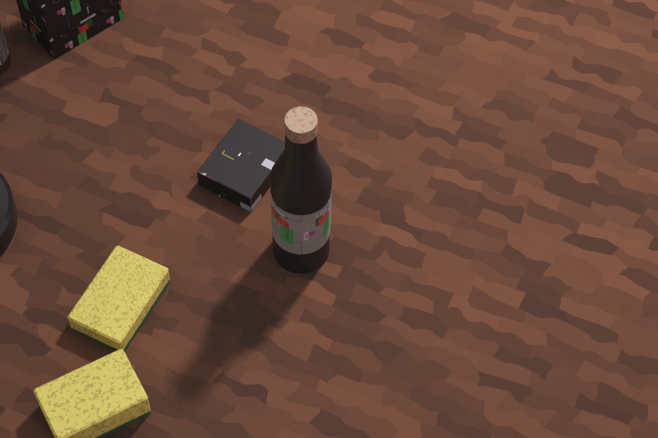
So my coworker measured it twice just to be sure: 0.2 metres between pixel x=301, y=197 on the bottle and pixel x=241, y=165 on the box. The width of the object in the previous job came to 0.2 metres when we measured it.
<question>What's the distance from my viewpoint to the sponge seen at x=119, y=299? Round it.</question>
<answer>1.5 metres.</answer>
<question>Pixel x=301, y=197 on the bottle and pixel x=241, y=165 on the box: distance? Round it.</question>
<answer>0.2 metres</answer>
